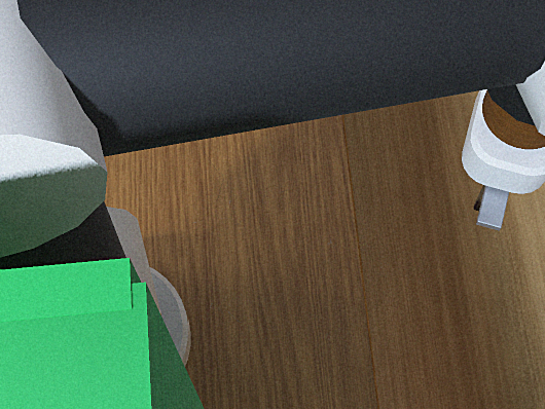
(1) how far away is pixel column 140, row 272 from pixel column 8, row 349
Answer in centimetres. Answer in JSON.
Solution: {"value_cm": 35.3}
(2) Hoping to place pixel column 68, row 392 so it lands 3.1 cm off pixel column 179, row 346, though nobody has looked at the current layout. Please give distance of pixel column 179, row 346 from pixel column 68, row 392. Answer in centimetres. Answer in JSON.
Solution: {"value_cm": 45.1}
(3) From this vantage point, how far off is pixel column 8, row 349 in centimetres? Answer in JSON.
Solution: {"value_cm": 18.1}
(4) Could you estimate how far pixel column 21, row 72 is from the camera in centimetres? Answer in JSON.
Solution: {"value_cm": 23.6}
